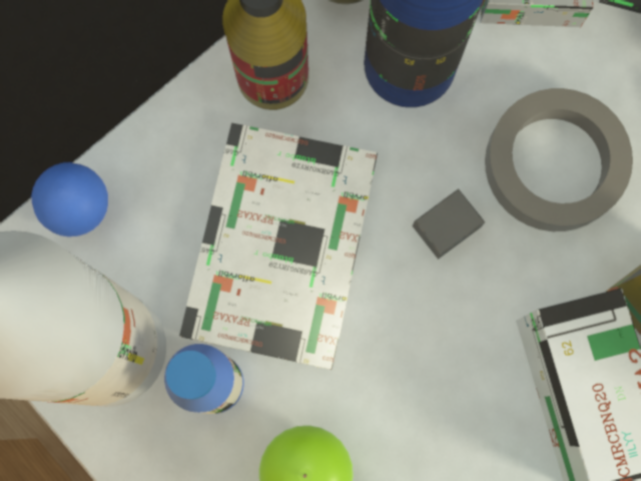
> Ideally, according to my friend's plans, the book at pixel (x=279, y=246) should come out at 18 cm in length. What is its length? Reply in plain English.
around 17.3 cm
